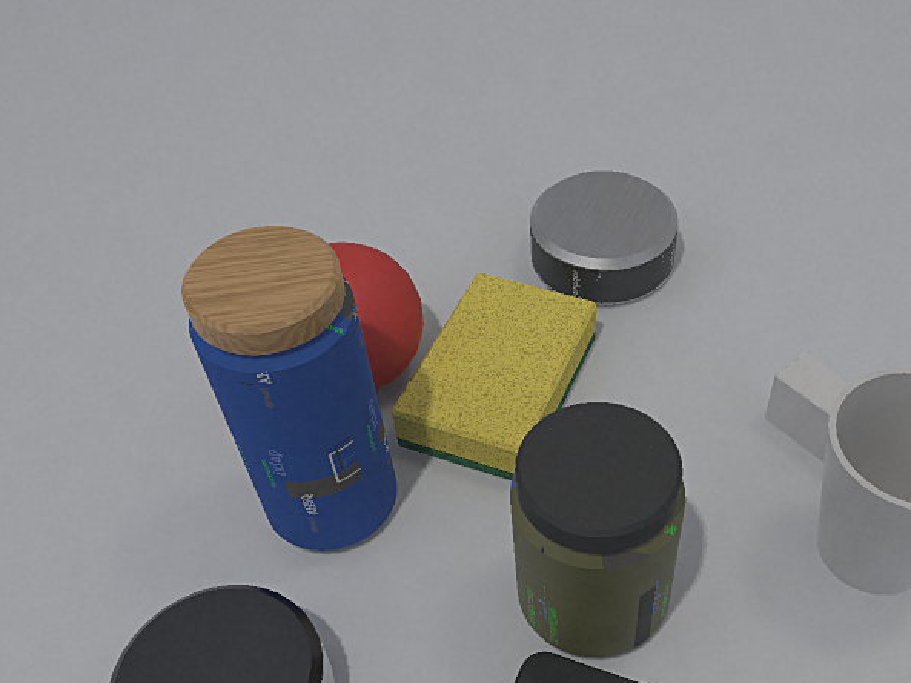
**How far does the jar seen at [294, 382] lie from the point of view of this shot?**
37.7 cm.

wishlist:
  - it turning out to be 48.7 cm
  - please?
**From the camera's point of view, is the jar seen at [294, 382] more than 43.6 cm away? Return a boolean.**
False

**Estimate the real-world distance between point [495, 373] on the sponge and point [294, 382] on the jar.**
14.5 cm.

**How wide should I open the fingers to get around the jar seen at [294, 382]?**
6.1 cm.

